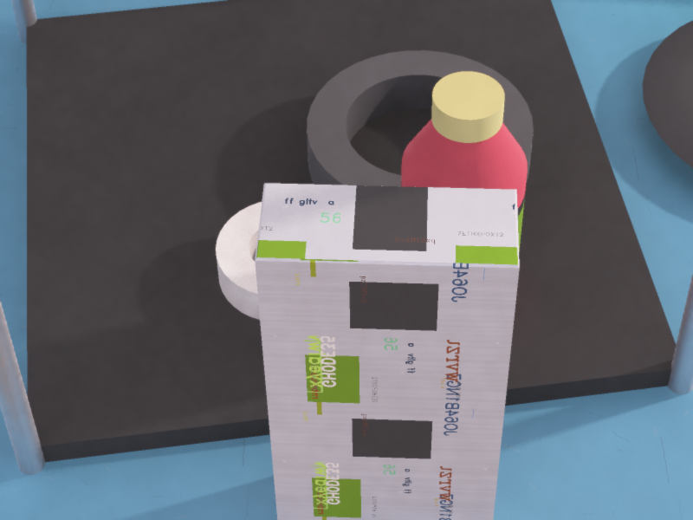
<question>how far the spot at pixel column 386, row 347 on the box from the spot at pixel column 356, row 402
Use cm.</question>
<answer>3.6 centimeters</answer>
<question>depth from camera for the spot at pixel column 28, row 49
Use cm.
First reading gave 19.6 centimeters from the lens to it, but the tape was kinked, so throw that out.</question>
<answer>86.5 centimeters</answer>
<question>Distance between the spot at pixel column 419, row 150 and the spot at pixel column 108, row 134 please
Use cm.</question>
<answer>22.6 centimeters</answer>
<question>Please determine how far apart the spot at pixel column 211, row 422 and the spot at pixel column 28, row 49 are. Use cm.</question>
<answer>28.4 centimeters</answer>
